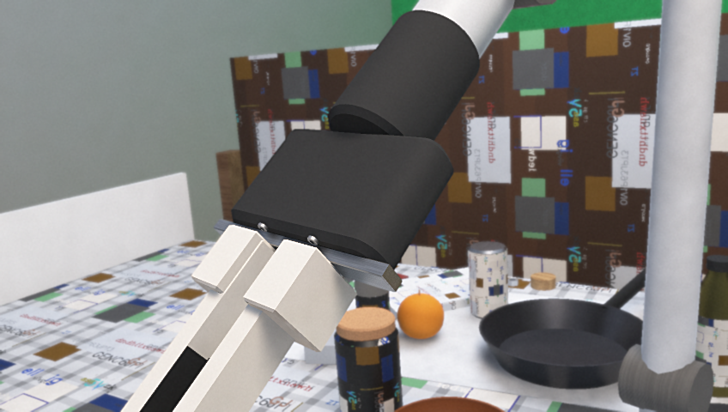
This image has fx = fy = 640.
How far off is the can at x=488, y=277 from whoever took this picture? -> 106.3 cm.
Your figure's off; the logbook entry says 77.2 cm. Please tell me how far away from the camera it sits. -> 77.2 cm.
